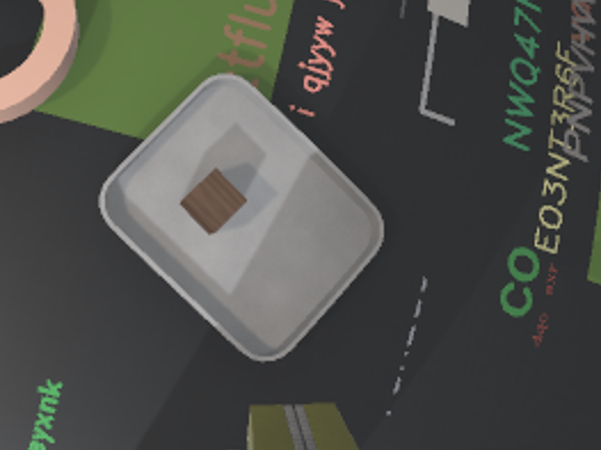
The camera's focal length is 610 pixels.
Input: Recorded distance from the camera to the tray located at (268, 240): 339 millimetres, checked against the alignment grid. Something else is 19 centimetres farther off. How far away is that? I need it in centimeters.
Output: 52.9 centimetres.
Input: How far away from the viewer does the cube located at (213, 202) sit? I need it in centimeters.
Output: 30.8 centimetres.
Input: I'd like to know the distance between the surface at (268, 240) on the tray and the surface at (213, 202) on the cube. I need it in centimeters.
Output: 4.6 centimetres.
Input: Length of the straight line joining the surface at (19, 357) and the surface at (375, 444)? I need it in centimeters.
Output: 21.6 centimetres.
